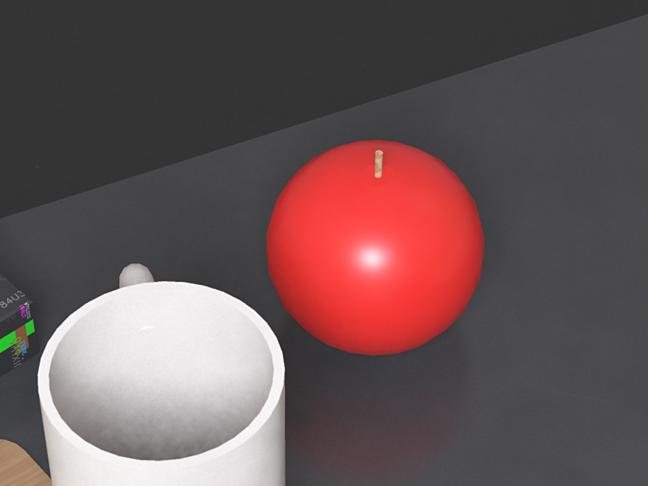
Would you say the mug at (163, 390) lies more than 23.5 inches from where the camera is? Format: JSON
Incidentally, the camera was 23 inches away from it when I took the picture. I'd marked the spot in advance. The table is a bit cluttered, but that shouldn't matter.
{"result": false}

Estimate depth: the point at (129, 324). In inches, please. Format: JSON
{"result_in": 22.1}

